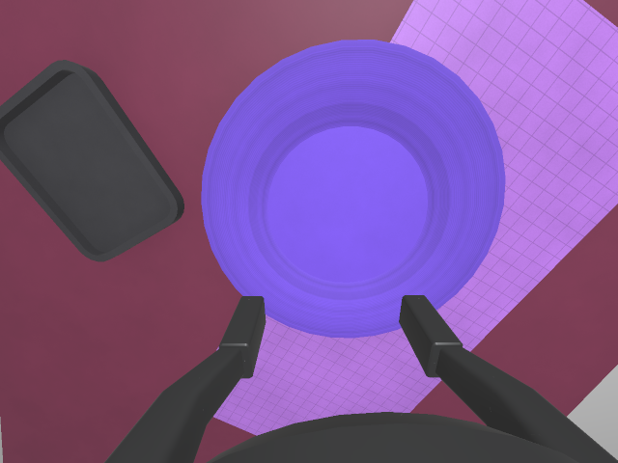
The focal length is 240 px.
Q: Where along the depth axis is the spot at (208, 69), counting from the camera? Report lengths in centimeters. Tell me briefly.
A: Roughly 16.7 cm.
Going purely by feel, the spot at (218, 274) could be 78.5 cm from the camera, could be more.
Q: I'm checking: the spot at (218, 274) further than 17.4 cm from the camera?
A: yes
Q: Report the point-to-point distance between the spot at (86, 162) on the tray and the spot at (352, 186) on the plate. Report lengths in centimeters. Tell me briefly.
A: Straight line: 20.6 cm.
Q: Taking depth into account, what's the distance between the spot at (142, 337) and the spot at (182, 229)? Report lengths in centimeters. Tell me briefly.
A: Roughly 12.7 cm in a straight line.
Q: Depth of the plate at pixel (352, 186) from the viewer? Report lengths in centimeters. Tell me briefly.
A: Depth: 18 cm.
